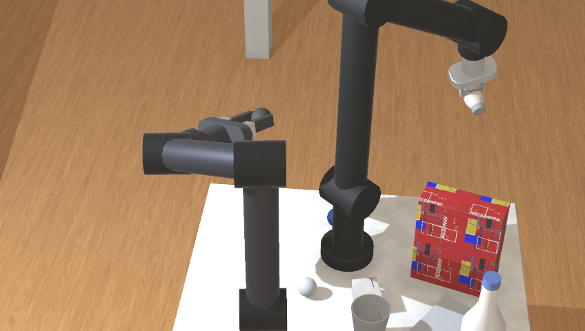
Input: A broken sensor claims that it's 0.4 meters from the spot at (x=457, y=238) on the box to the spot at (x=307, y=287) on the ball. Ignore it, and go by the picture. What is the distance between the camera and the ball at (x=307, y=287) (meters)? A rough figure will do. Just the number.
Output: 2
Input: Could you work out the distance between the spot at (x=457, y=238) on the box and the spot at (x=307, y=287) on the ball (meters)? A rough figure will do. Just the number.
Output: 0.3
